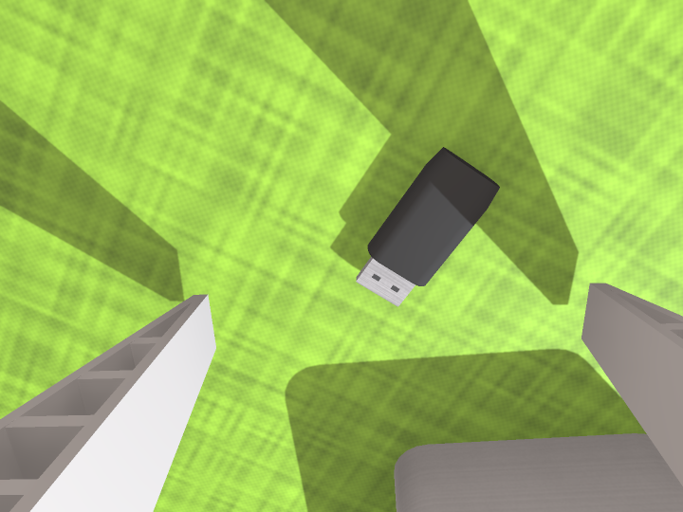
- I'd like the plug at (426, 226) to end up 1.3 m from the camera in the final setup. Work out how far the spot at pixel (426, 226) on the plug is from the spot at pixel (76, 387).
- about 0.084 m
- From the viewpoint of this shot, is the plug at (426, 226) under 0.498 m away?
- yep
